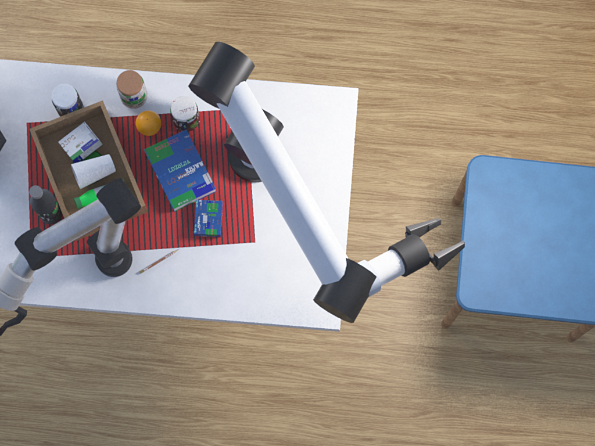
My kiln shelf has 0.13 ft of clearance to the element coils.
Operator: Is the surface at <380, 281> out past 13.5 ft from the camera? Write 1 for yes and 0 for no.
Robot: 0
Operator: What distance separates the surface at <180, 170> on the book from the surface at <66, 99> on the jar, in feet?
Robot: 1.1
